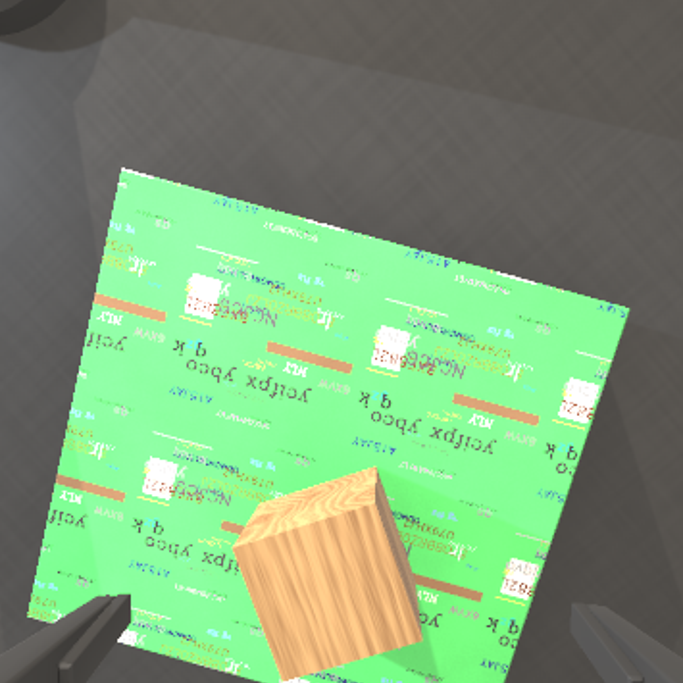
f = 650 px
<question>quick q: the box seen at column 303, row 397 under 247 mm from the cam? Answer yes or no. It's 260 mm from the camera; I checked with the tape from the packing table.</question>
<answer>No.</answer>
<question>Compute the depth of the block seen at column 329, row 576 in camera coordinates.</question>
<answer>212 mm.</answer>
